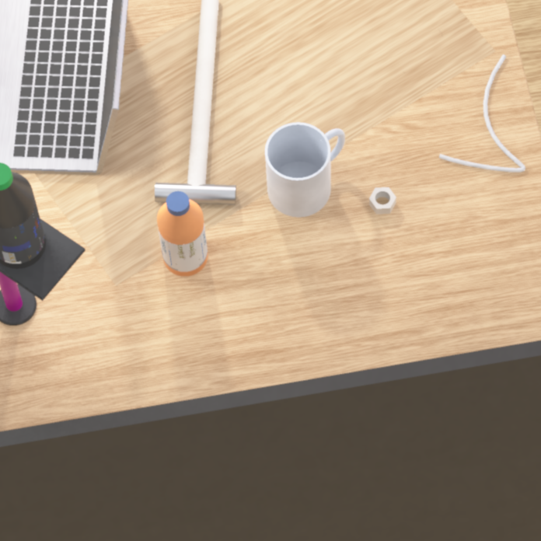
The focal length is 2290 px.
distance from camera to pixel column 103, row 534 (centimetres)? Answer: 314 centimeters
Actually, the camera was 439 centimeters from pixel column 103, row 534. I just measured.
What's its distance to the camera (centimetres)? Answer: 439 centimeters
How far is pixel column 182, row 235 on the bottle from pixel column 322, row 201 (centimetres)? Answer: 32 centimeters
